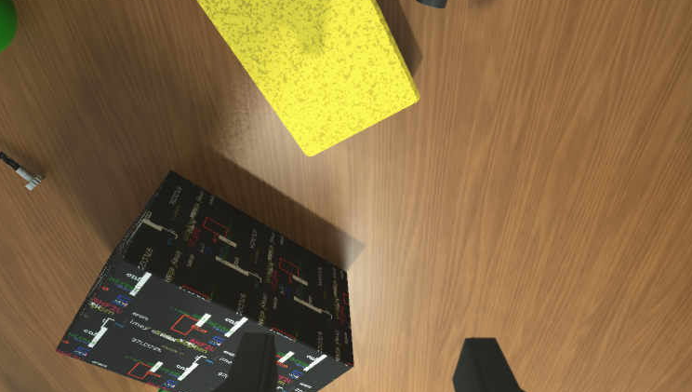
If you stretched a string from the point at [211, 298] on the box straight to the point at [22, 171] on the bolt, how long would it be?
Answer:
approximately 143mm
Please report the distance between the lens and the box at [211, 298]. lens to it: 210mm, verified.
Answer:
210mm
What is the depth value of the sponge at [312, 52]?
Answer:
approximately 193mm
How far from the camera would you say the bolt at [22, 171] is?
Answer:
approximately 241mm
